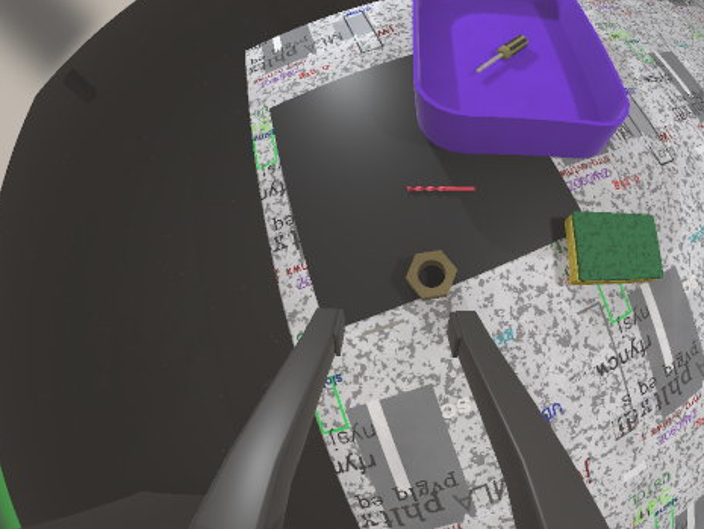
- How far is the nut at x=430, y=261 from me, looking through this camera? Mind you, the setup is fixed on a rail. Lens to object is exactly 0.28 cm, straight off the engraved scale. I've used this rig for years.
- I think there's been a mix-up: it looks like 0.277 m, not 0.28 cm.
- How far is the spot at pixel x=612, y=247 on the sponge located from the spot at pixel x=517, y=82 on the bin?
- approx. 0.225 m
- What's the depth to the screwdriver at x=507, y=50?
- approx. 0.305 m
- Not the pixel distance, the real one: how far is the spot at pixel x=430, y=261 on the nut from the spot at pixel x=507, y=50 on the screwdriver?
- approx. 0.287 m
